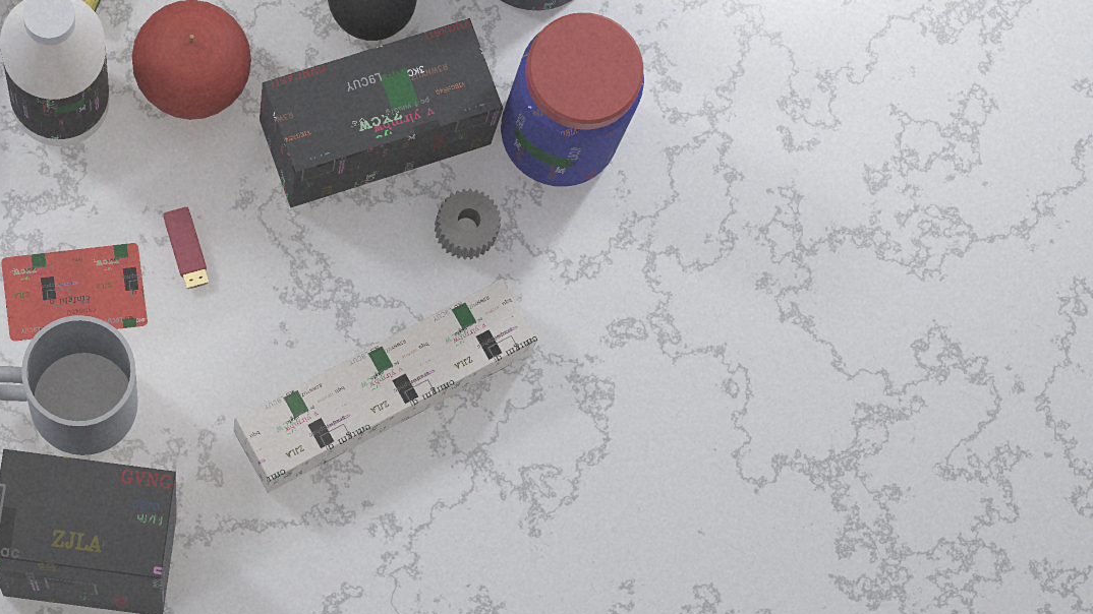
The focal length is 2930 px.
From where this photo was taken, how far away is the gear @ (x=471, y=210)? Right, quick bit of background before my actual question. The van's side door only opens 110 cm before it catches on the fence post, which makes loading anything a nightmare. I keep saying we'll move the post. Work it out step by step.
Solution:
Physical size: about 3.9 cm
Edges: (439, 211), (495, 236)
Apparent size = sqrt((495 - 439)^2 + (236 - 211)^2) = 61 px
Depth = focal length * physical size / apparent size = 2930 * 3.9 / 61 = 187.3 cm
